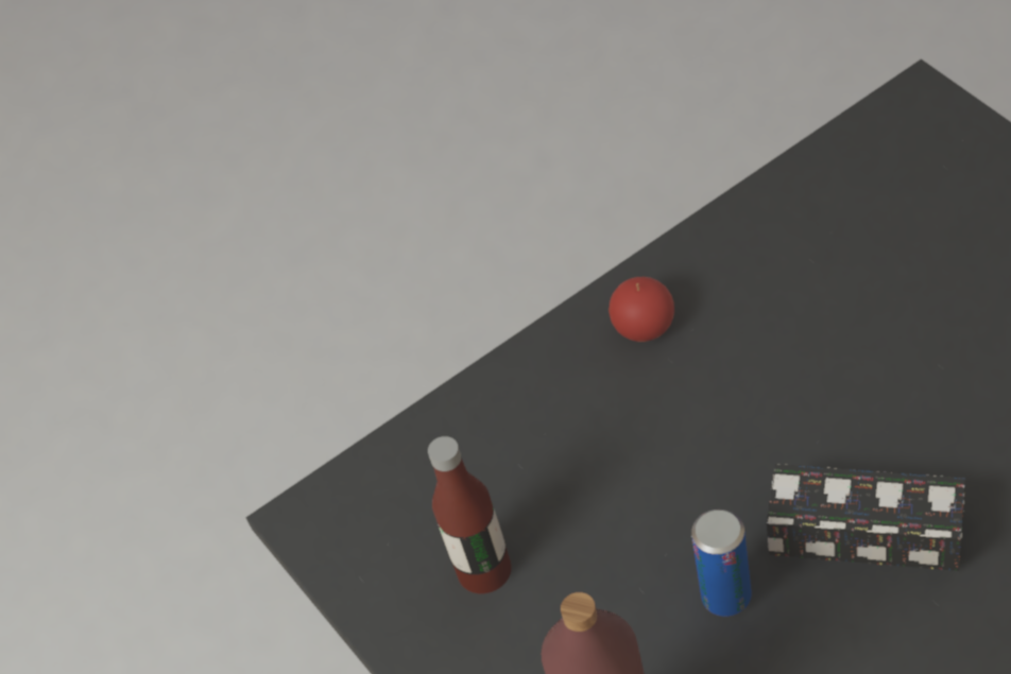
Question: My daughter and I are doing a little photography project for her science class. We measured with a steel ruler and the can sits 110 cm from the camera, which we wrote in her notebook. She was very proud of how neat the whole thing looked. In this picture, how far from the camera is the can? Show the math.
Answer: Distance = 110.0 cm (given)
Answer: 110.0 cm
